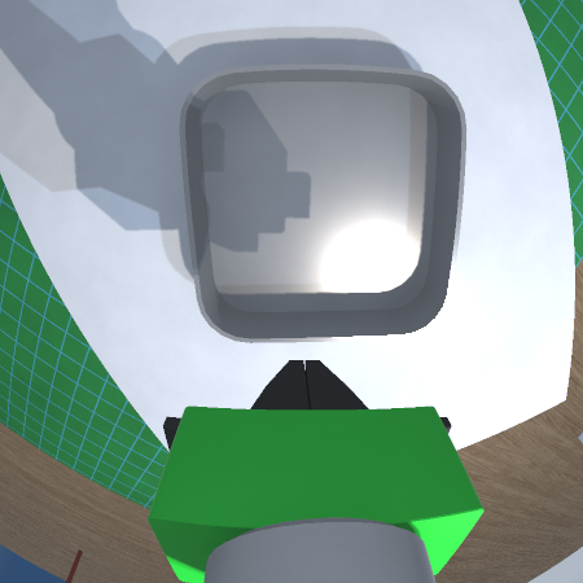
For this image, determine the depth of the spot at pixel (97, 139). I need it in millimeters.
198 millimetres
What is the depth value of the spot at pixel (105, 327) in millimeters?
255 millimetres
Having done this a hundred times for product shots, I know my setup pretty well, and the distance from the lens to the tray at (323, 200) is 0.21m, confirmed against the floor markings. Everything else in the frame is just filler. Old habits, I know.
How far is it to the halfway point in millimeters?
105 millimetres
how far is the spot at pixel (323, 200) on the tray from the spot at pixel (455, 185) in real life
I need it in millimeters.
79 millimetres
